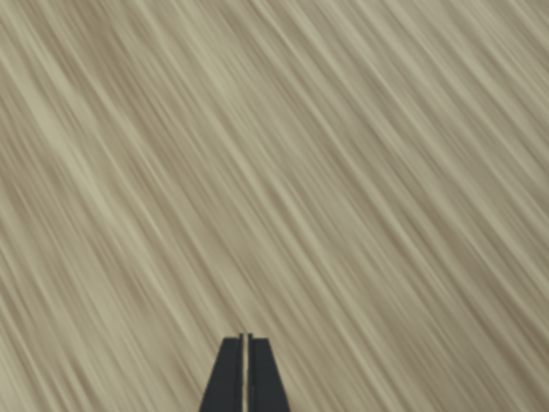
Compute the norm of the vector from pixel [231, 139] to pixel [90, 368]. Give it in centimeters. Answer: I get 8.2 centimeters.
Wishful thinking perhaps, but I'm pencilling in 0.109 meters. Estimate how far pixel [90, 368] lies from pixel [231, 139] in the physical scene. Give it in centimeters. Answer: Roughly 8.2 centimeters.
